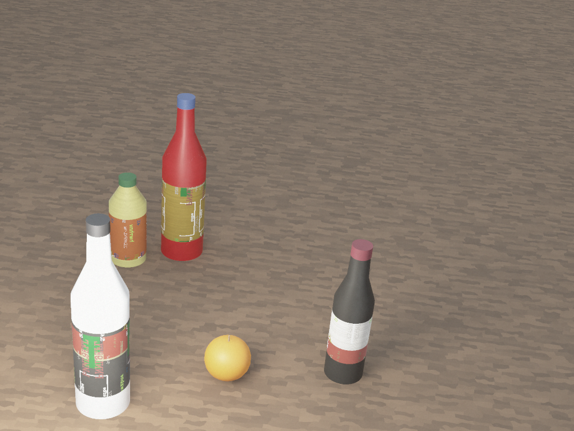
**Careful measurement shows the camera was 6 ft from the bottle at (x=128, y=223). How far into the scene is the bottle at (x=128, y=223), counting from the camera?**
6 ft

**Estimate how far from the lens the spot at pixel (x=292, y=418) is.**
5 ft

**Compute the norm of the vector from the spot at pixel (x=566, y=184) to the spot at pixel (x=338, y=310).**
3.7 ft

